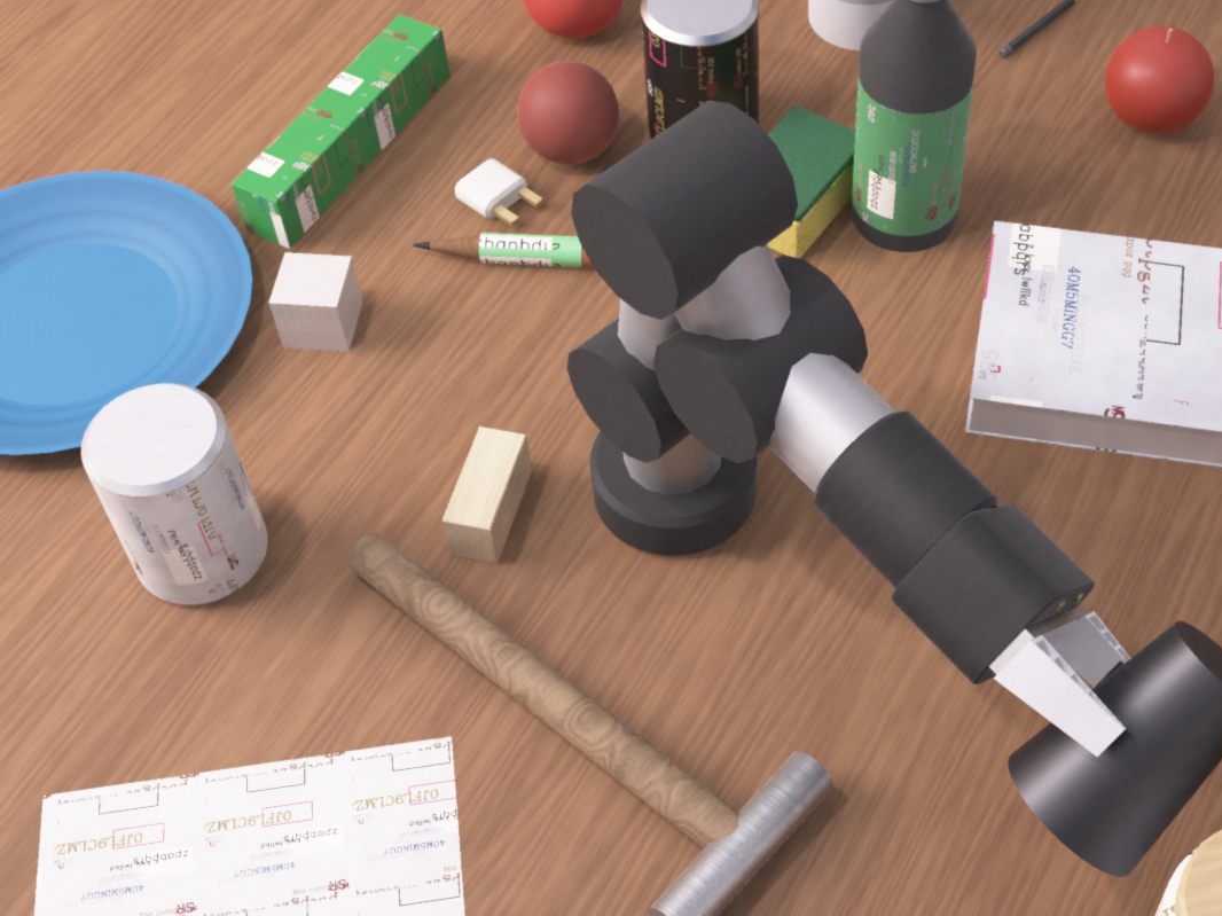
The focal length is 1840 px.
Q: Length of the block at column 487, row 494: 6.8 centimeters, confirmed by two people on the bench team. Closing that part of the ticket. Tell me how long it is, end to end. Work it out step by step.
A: Real span ≈ 6.8 cm (your figure)
No estimate is needed, so the answer is 6.8 cm.
